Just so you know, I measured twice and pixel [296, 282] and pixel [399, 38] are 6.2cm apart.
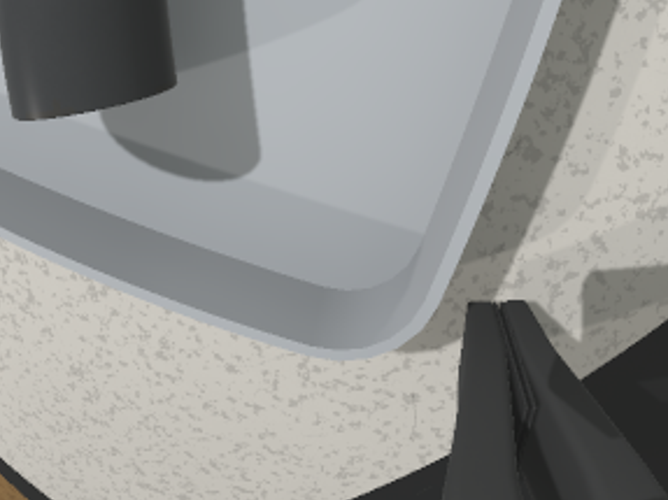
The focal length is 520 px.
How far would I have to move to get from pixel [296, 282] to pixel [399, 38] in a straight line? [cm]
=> 6.2cm
